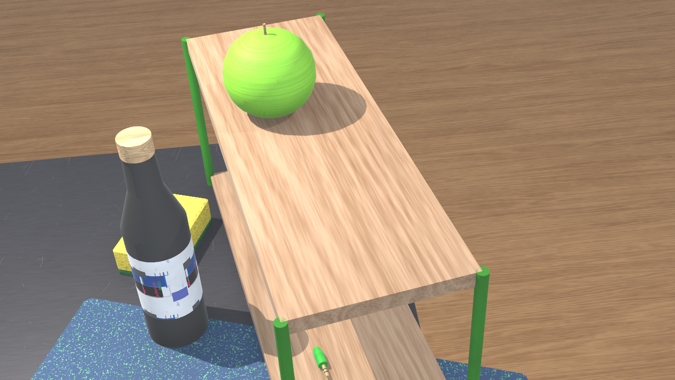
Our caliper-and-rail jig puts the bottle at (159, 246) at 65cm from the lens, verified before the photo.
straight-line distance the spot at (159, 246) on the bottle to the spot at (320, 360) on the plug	15.9cm.
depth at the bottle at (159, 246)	65cm.
